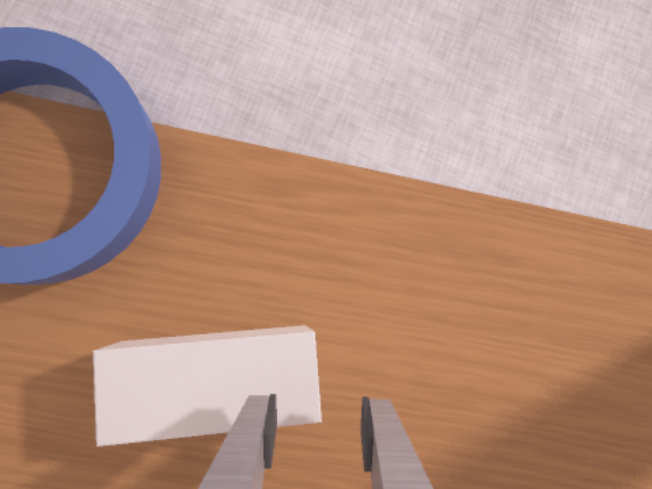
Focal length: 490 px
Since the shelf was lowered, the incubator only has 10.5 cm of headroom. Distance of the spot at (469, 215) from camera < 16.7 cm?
no
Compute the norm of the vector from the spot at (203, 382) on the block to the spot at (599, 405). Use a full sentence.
Measured in 3D, the distance from the spot at (203, 382) on the block to the spot at (599, 405) is 18.7 cm.
